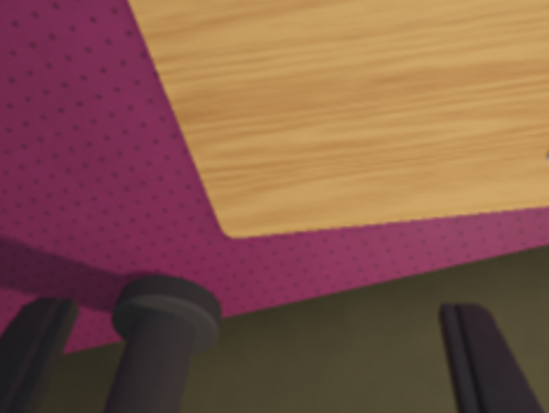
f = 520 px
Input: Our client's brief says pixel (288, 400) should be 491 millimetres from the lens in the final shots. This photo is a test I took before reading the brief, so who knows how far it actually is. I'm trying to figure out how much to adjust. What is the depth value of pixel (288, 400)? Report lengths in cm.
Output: Approximately 66.9 centimeters.
